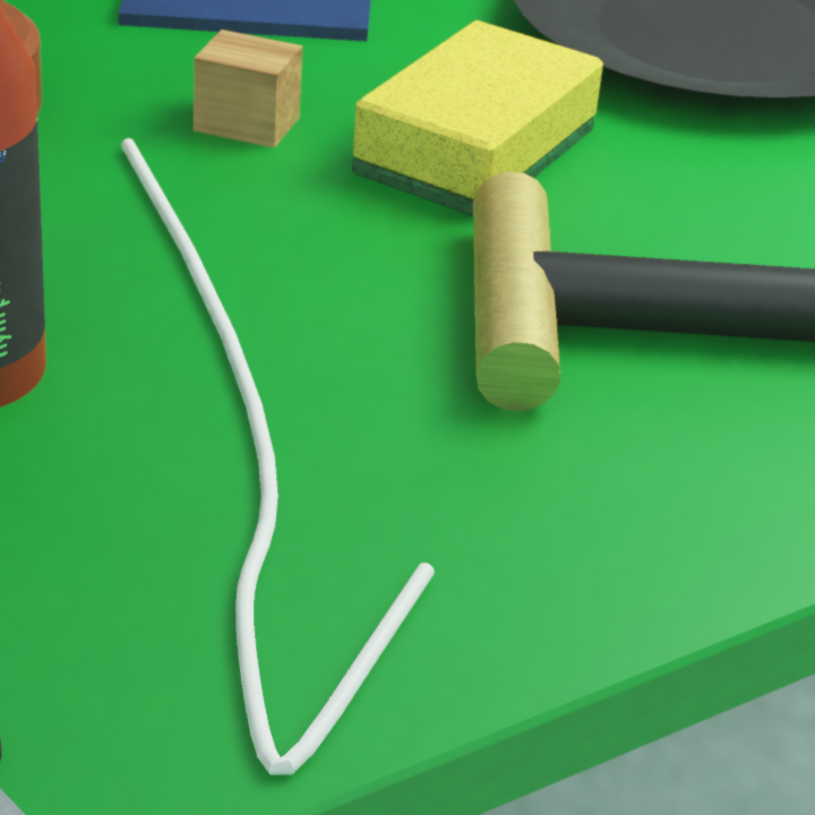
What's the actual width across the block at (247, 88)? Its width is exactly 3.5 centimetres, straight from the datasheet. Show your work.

True size = 3.5 cm (from the question)
There's nothing to calculate: the width is 3.5 cm.
